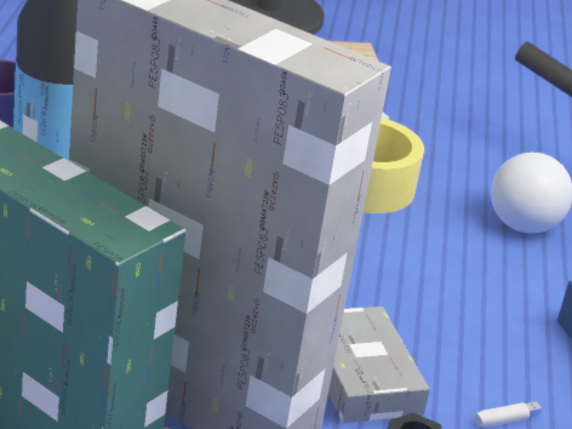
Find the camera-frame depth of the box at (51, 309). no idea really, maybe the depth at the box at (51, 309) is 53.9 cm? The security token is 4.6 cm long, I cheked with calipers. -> 90.1 cm.
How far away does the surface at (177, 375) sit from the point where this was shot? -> 101.7 cm.
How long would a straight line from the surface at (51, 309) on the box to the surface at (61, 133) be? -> 28.4 cm.
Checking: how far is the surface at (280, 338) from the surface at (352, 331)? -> 17.6 cm.
